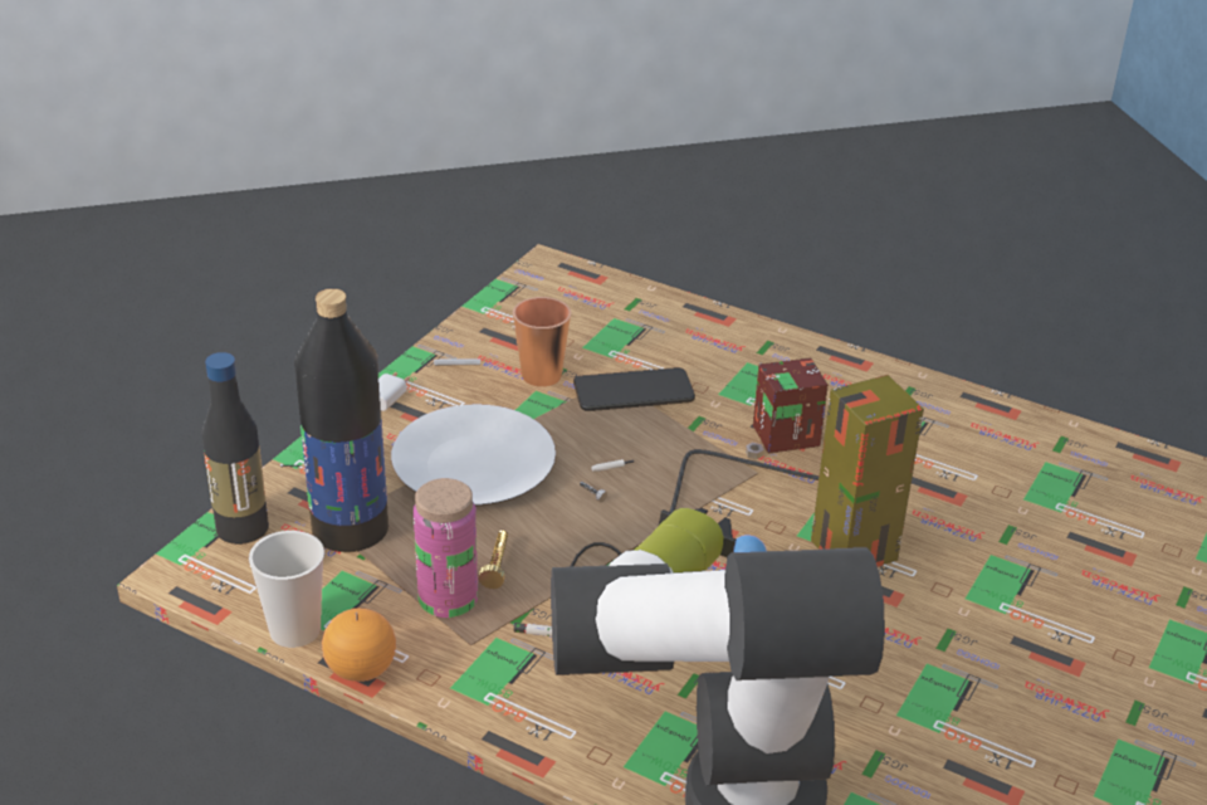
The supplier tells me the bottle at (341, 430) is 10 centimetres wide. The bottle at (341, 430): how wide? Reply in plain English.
Using the given value, 10 centimetres.
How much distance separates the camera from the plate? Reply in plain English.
That's 234 centimetres.
